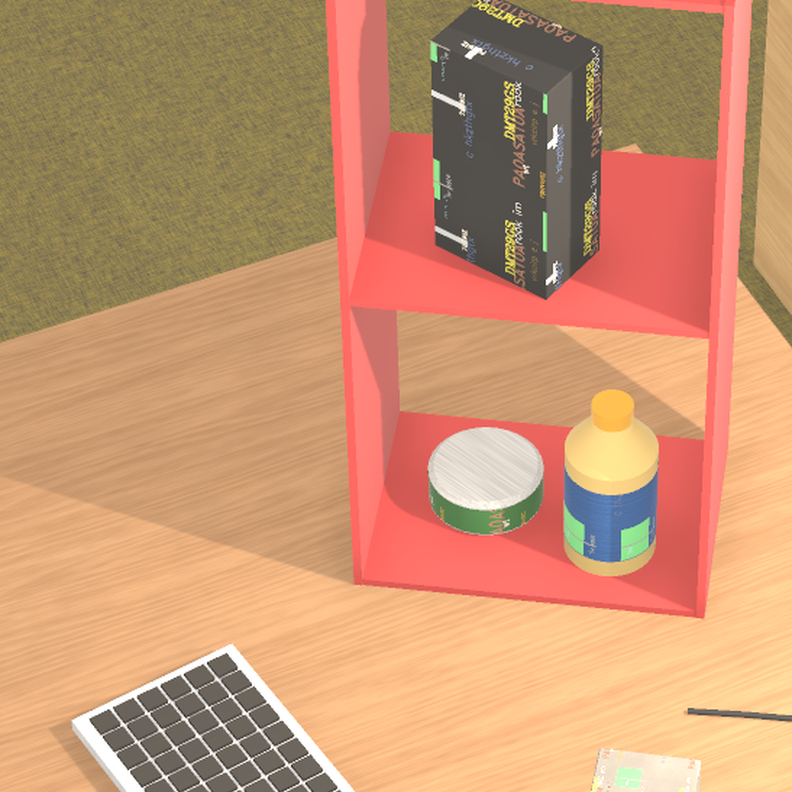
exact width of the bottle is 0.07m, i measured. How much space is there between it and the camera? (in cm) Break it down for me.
Actual span: about 7.0 cm (your figure)
Edge pixels: (565, 481), (657, 484)
Span in the image = sqrt((657 - 565)^2 + (484 - 481)^2) = 92 px
Focal length: about 3830 px
Distance from the camera = focal length * actual span / span in the image = 3830 * 7.0 / 92 = 291.4 cm
